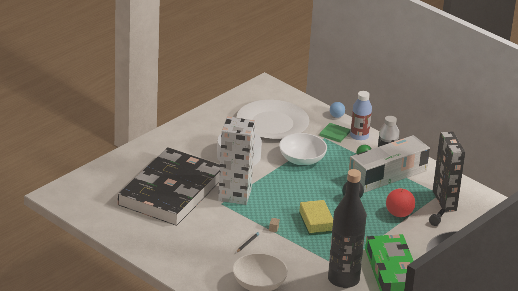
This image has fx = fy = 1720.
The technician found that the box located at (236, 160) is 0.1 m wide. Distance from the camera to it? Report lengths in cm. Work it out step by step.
Actual size = 10.0 cm (given)
Edge pixels: (220, 159), (253, 161)
Size in pixels = sqrt((253 - 220)^2 + (161 - 159)^2) = 33 px
Depth = focal length * actual size / size in pixels = 1720 * 10.0 / 33 = 521.2 cm
